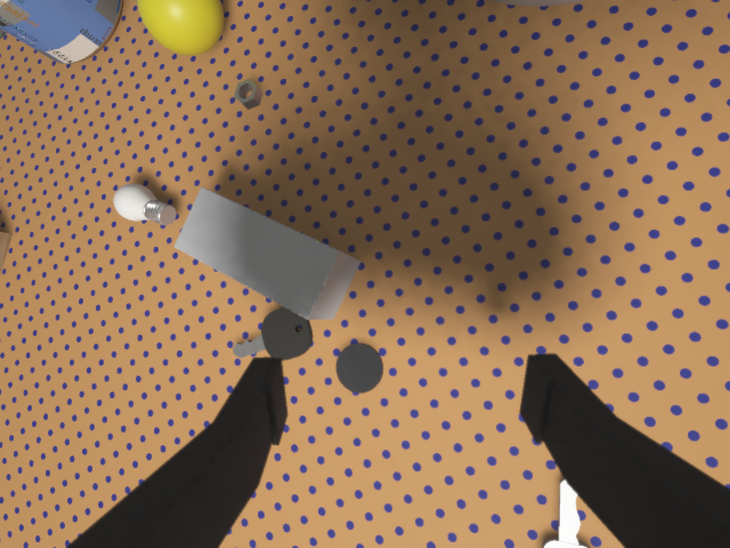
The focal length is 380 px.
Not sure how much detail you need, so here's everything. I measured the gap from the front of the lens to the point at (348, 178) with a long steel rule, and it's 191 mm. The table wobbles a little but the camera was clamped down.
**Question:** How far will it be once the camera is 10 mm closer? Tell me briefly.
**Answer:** Going by the figure you gave, it's 181 mm.

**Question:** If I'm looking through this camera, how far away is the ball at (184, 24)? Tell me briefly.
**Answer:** The depth is 192 mm.

